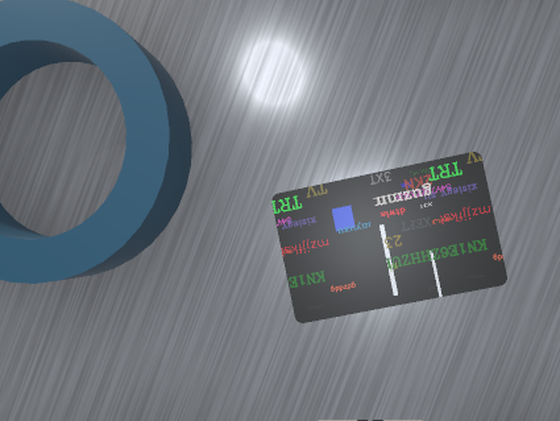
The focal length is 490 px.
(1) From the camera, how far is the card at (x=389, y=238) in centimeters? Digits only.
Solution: 19.5
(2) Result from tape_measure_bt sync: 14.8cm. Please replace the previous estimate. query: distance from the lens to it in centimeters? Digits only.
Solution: 14.8
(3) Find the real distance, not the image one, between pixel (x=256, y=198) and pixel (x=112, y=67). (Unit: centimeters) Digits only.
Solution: 5.5
